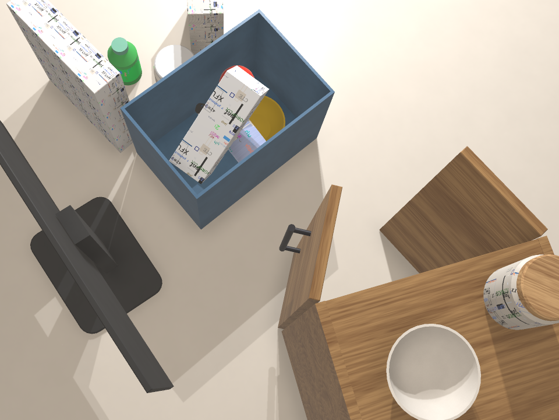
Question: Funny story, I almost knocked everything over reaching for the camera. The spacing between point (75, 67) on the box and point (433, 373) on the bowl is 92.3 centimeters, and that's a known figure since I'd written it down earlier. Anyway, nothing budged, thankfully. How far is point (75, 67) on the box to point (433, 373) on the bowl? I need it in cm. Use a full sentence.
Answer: Measured in 3D, the distance from point (75, 67) on the box to point (433, 373) on the bowl is 92.3 centimeters.

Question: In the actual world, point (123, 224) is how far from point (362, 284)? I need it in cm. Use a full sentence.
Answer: The straight-line distance between point (123, 224) and point (362, 284) is 62 centimeters.

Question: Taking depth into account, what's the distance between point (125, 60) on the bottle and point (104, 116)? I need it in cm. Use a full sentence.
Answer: Going straight from point (125, 60) on the bottle to point (104, 116) covers 23.8 centimeters.

